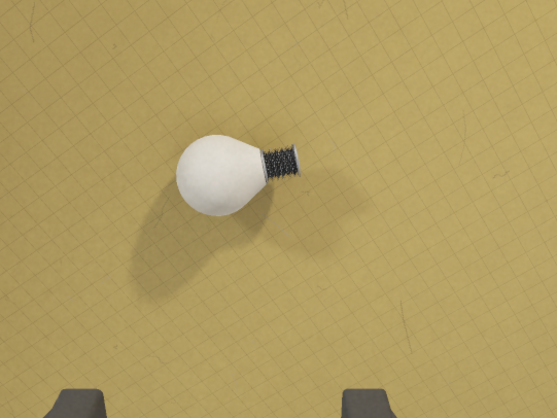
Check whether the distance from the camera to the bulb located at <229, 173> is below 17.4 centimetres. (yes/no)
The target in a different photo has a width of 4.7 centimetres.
No
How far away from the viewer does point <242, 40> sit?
Around 25 centimetres
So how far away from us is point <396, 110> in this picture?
Around 26.6 centimetres
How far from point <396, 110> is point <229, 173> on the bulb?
Around 9.2 centimetres
